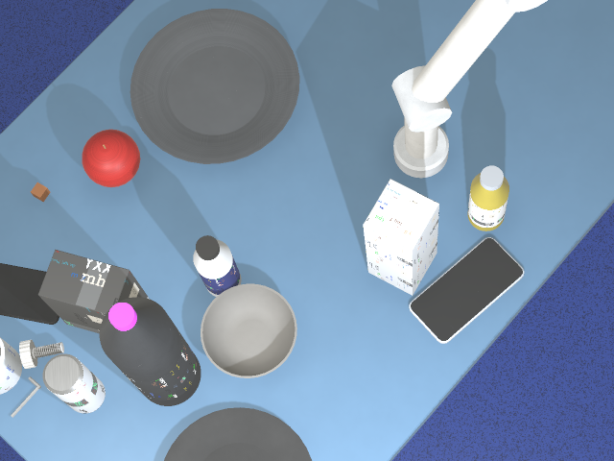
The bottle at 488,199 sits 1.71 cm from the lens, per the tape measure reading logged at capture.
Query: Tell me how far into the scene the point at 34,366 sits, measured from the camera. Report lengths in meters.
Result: Around 1.78 m.
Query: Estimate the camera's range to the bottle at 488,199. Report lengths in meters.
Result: It looks closer to 1.71 m, so I'd double-check that 1.71 cm.
